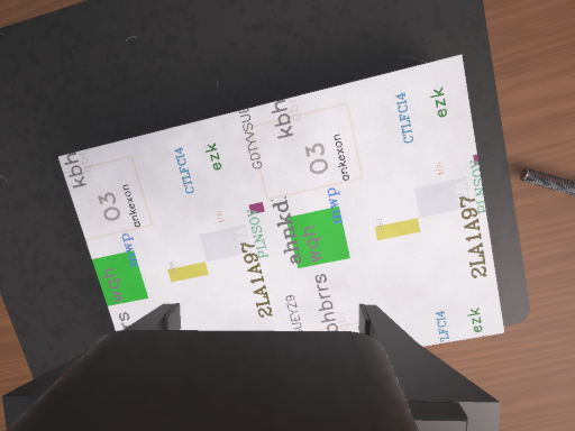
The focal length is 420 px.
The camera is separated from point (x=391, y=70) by 23.8 centimetres.
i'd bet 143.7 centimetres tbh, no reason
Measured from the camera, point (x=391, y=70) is 23.8 centimetres away.
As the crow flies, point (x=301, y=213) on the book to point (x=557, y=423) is 22.4 centimetres.
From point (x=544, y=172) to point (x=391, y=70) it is 10.7 centimetres.
